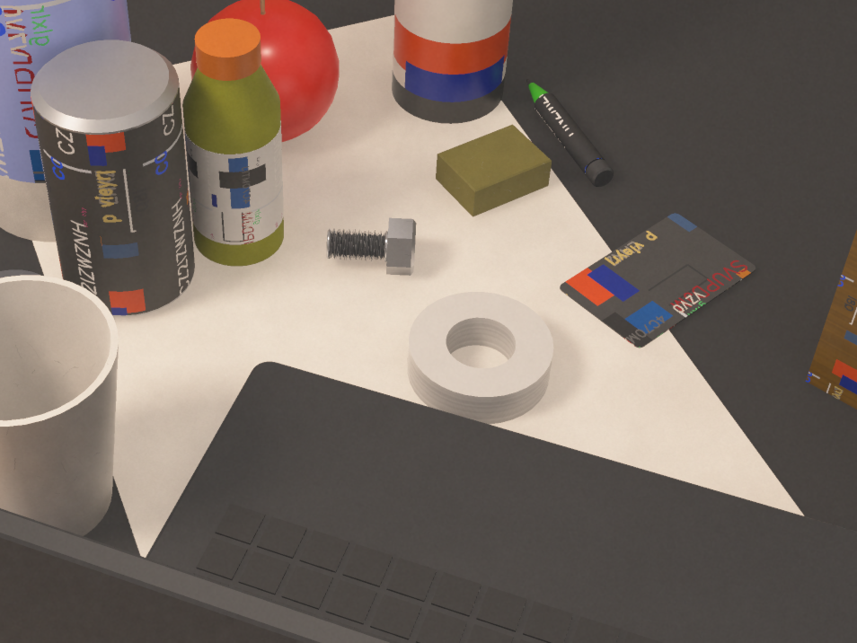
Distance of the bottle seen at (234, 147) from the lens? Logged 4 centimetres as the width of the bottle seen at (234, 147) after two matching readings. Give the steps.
Actual size = 4.0 cm, as given
Edges: (186, 144), (280, 140)
Apparent size = sqrt((280 - 186)**2 + (144 - 140)**2) = 94 px
Focal length ~ 1530 px
Distance = focal length * actual size / apparent size = 1530 * 4.0 / 94 = 65.1 cm
